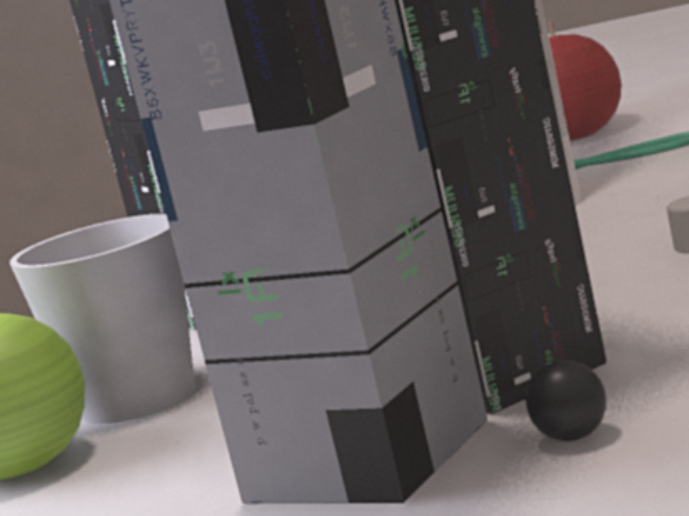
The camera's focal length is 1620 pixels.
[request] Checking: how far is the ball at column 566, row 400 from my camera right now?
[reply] about 56 cm
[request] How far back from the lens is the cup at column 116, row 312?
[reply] about 70.3 cm
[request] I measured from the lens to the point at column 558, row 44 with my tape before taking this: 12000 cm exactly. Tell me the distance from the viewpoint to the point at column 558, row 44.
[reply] 12000 cm can't be right. It looks like about 108.1 cm.
